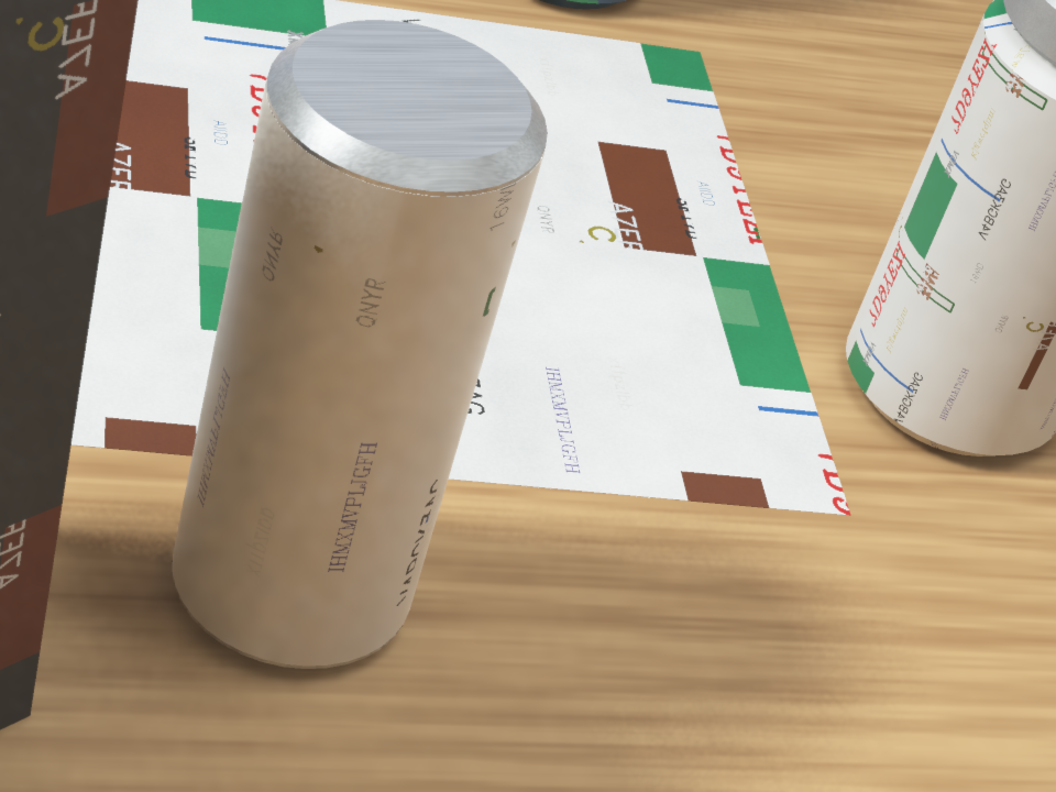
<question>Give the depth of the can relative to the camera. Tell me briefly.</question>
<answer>Looks like 42.8 centimetres.</answer>
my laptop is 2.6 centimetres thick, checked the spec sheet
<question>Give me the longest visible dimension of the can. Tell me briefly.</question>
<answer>around 13.8 centimetres</answer>
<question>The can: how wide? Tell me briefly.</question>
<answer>5.2 centimetres, roughly.</answer>
